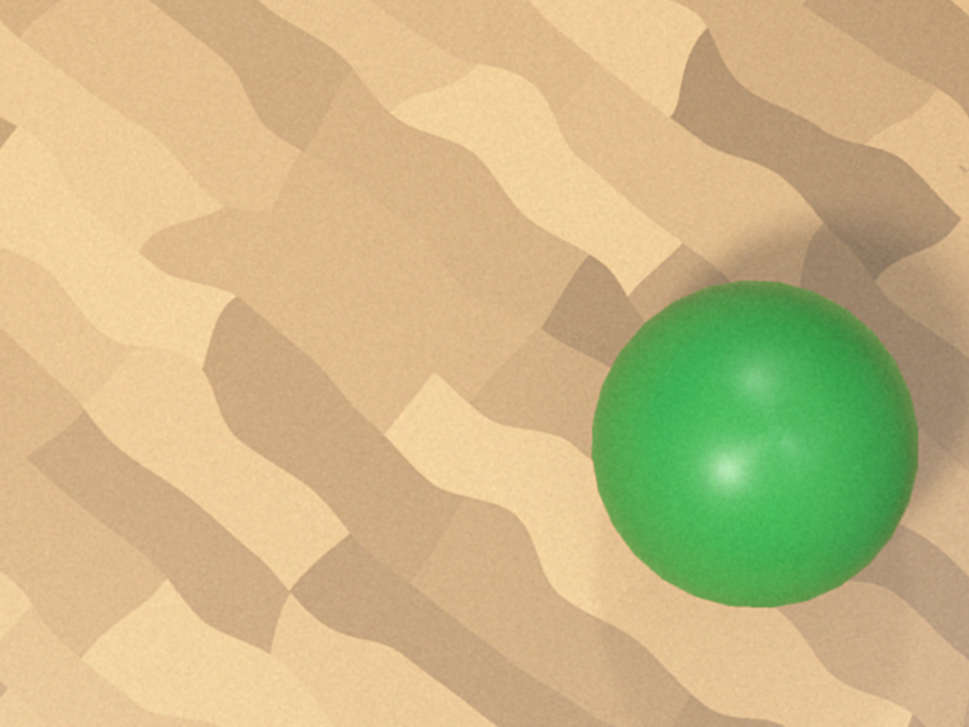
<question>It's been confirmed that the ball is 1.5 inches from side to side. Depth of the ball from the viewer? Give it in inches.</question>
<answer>Around 11.9 inches</answer>
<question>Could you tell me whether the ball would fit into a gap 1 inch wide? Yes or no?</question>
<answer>No</answer>
